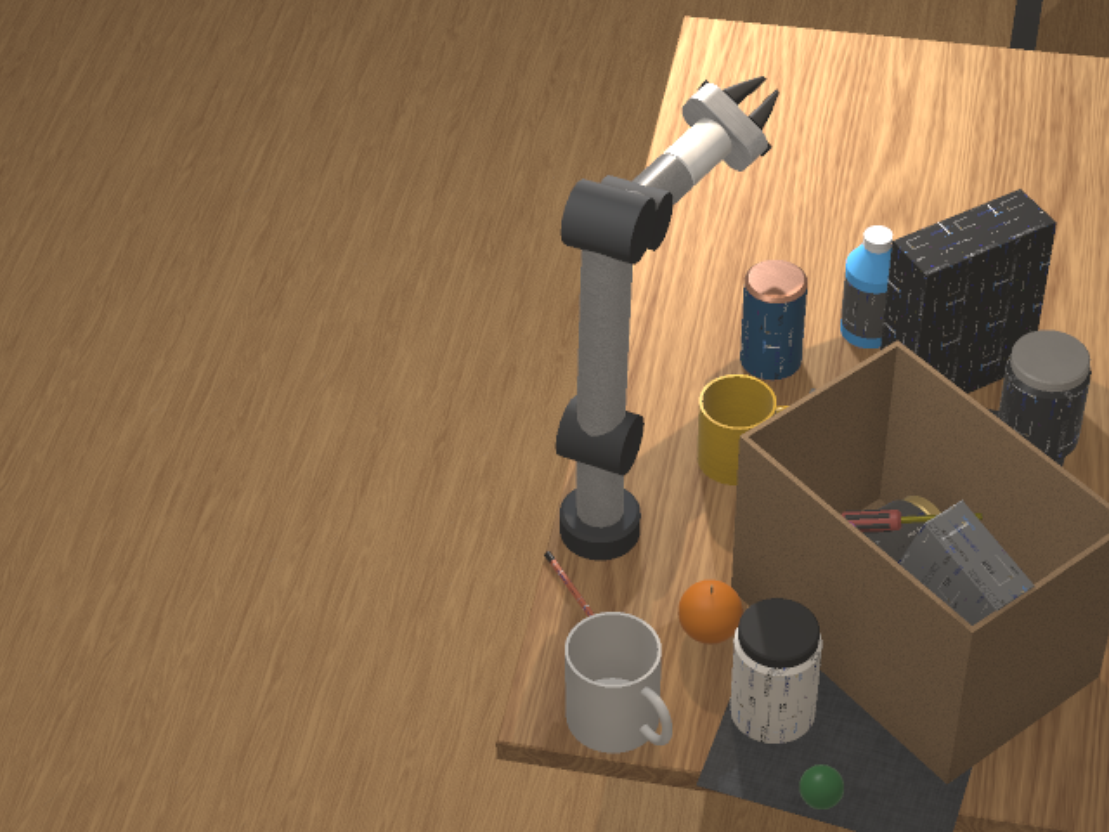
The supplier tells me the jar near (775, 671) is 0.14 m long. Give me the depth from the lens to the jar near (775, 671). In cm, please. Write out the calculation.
True size ~ 14.0 cm (given)
Edges: (771, 743), (780, 599)
Apparent size = sqrt((780 - 771)**2 + (743 - 599)**2) = 144 px
Focal length ~ 2490 px
Depth = focal length * true size / apparent size = 2490 * 14.0 / 144 = 242.1 cm
